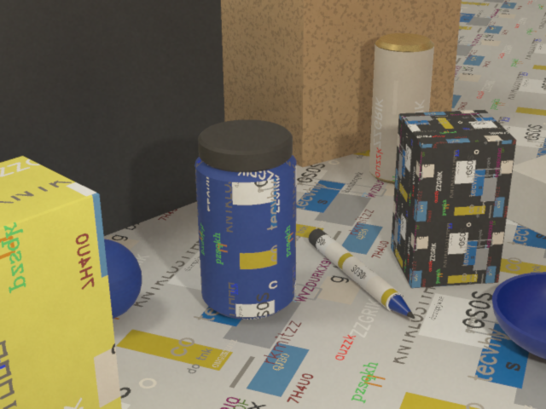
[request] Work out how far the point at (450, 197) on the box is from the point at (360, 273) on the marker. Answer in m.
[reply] Around 0.087 m, point to point.
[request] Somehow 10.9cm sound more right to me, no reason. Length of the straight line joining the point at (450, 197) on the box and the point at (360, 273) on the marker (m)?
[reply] About 0.087 m, straight-line.
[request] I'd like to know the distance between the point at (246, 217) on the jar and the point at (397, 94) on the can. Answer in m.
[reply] roughly 0.267 m
